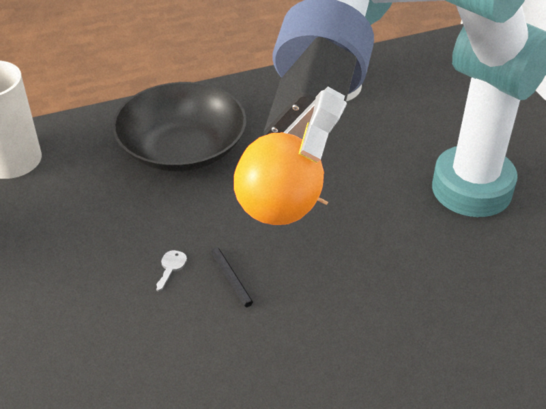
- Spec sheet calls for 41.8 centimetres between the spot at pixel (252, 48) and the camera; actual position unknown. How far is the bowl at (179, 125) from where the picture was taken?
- Approximately 96.7 centimetres
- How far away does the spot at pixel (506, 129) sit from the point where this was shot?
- Approximately 80.3 centimetres
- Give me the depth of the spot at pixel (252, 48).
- Approximately 267.8 centimetres
